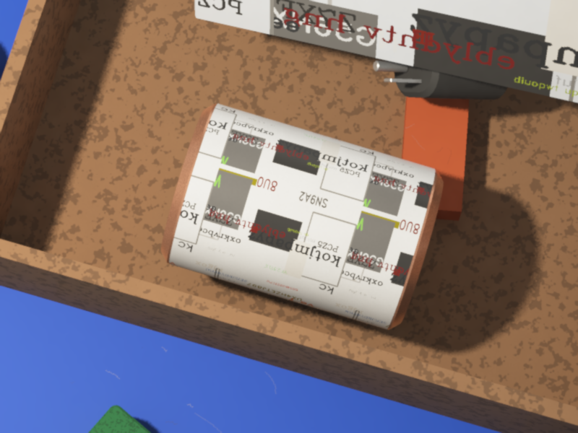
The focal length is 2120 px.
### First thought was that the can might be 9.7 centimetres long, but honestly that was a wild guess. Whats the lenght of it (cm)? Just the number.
10.9

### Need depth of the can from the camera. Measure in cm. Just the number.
90

